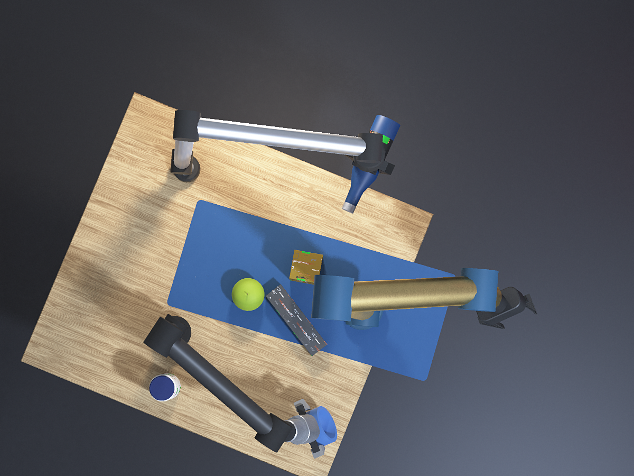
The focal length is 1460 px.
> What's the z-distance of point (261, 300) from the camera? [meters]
3.66 m
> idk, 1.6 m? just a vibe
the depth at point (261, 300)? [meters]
3.66 m
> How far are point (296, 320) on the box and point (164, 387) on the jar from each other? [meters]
0.37 m
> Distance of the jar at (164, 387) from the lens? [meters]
3.55 m
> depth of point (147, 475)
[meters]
4.46 m
